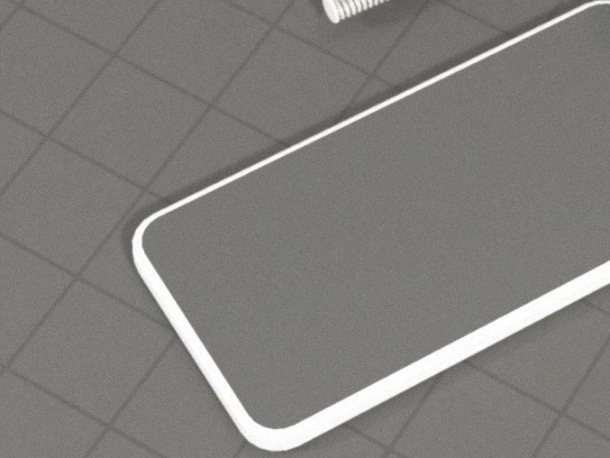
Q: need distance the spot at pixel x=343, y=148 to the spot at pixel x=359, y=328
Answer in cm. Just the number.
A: 5.2
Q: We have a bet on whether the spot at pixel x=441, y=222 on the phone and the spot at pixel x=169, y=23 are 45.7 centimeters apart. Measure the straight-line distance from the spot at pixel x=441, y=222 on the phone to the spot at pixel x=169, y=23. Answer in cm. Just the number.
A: 9.6
